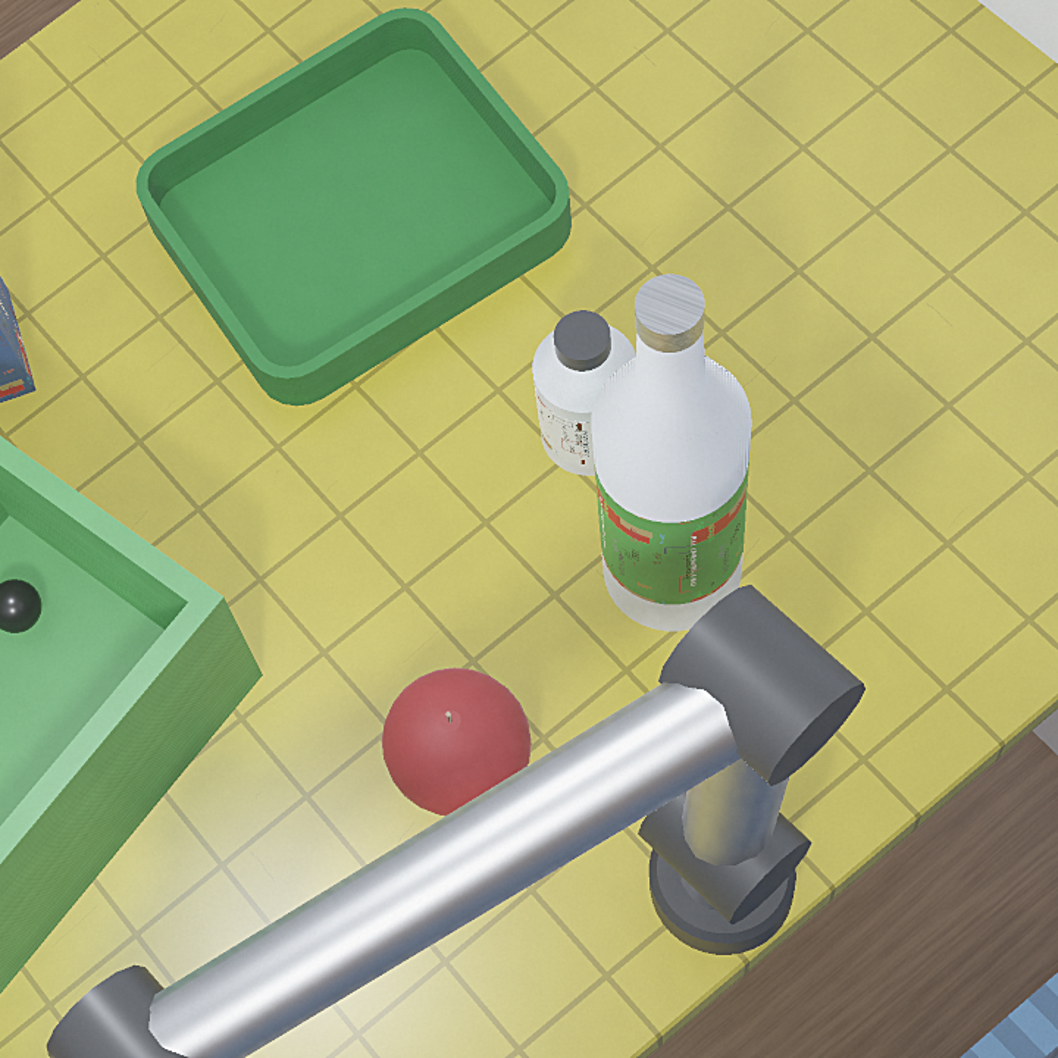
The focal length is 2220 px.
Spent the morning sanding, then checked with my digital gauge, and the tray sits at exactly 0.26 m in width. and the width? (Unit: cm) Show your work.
True span ≈ 26.0 cm (given)
So the width is 26.0 cm.
